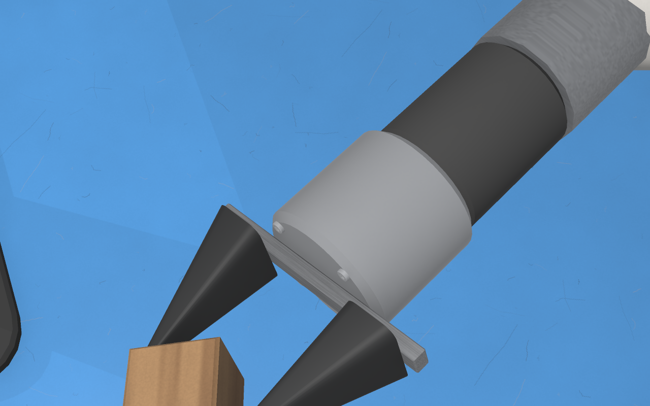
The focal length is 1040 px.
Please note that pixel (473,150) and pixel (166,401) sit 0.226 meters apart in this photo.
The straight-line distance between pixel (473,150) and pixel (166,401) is 0.226 meters.
